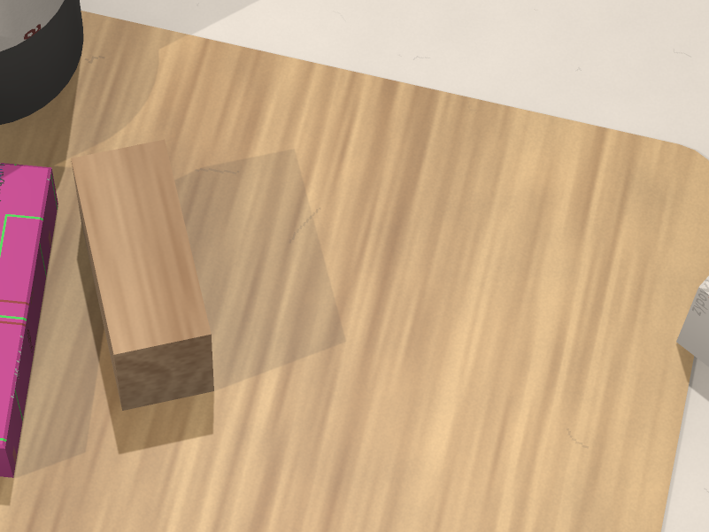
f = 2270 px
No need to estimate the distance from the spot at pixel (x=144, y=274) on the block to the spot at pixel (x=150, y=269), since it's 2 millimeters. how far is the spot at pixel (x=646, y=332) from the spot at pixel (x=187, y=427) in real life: Roughly 118 millimeters.
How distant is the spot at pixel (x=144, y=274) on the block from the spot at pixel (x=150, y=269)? 2 millimeters.
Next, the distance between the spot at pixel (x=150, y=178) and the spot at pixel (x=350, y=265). Roughly 61 millimeters.
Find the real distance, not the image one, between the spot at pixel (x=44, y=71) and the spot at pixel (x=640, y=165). Roughly 157 millimeters.
